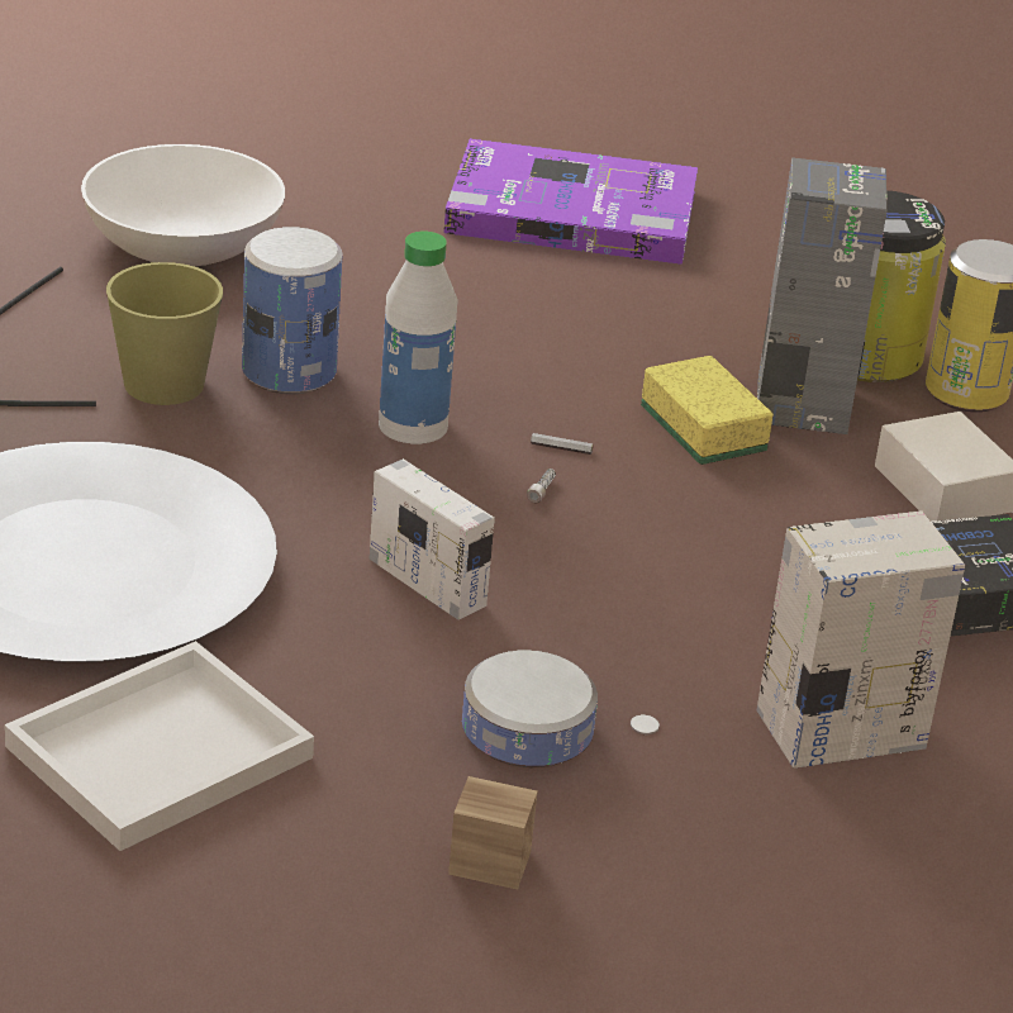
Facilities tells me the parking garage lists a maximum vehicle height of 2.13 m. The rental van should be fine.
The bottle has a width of 0.05 m.
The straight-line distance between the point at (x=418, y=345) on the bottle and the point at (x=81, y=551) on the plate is 0.3 m.
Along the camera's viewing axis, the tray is 1.64 m out.
